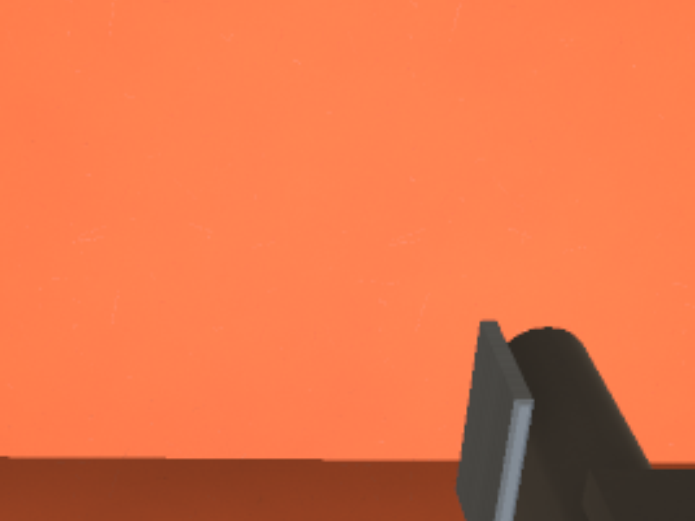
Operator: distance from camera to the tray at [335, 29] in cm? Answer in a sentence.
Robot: The z-distance from the camera to the tray at [335, 29] is 22.4 centimeters.
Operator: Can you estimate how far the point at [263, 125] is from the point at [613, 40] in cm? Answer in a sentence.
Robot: The straight-line distance between the point at [613, 40] and the point at [263, 125] is 6.2 centimeters.
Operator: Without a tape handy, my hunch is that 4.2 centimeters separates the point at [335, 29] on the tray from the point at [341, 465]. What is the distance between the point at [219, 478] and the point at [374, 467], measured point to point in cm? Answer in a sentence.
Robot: Measured point to point, the point at [219, 478] and the point at [374, 467] are 3.2 centimeters apart.
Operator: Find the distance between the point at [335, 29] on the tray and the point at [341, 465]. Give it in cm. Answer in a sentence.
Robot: The Euclidean distance from the point at [335, 29] on the tray to the point at [341, 465] measures 9.1 centimeters.
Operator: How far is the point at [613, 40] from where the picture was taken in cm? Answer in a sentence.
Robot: The point at [613, 40] has a depth from the camera of 23.1 centimeters.
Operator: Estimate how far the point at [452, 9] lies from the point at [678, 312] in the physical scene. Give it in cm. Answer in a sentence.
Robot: The 3D distance between the point at [678, 312] and the point at [452, 9] comes to 7.7 centimeters.
